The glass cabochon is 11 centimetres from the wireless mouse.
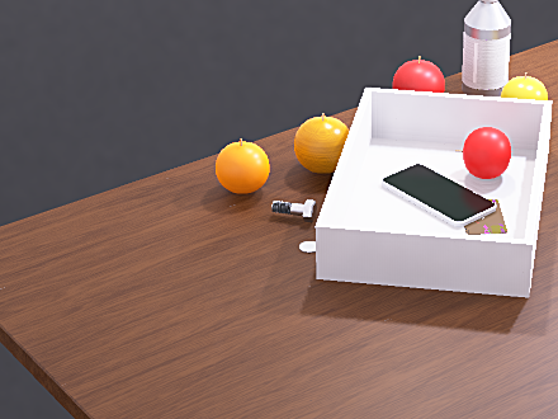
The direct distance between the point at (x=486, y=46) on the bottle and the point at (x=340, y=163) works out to 39 centimetres.
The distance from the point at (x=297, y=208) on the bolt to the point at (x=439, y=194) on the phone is 19 centimetres.
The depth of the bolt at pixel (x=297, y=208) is 205 centimetres.
